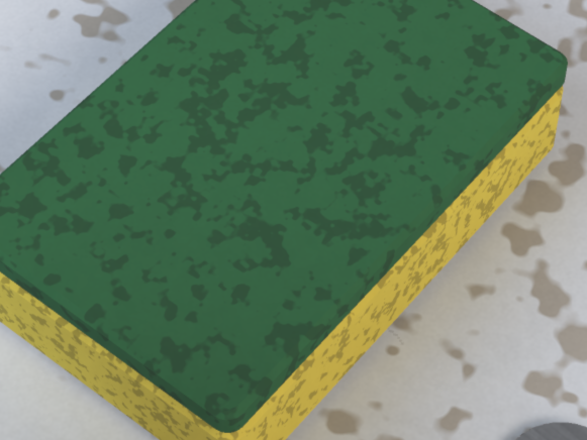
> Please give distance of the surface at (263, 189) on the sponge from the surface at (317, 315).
Looks like 2.5 cm.
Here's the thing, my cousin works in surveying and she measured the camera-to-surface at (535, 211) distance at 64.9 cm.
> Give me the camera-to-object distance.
According to the information above, 64.9 cm.
